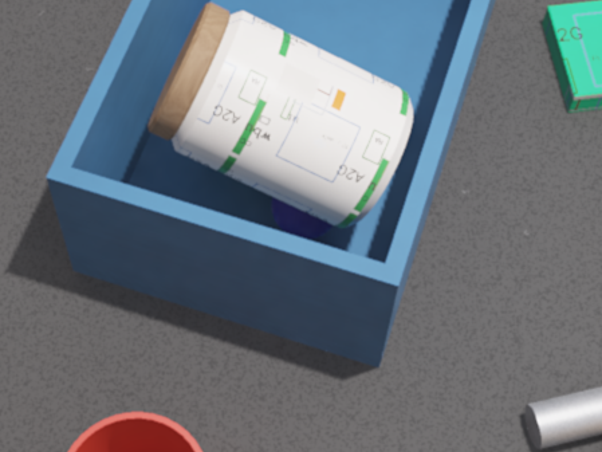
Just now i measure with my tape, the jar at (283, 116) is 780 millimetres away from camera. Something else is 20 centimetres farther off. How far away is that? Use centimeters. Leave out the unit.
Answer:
98
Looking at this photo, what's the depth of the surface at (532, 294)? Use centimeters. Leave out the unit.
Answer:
91.4
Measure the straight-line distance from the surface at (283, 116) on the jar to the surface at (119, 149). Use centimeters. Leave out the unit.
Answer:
16
